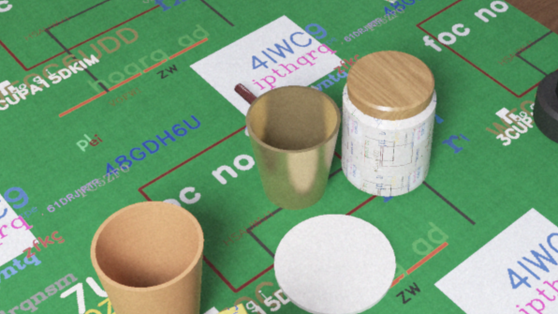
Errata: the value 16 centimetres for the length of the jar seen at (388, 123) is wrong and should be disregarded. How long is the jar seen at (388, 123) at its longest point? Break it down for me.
Distance from the camera ≈ 85.5 cm
Opposite edges: (386, 195), (390, 51)
Size in pixels = √((390 - 386)² + (195 - 51)²) = 144 px
Focal length ≈ 1010 px
Real size = distance from the camera × size in pixels / focal length = 85.5 × 144 / 1010 = 12.2 cm
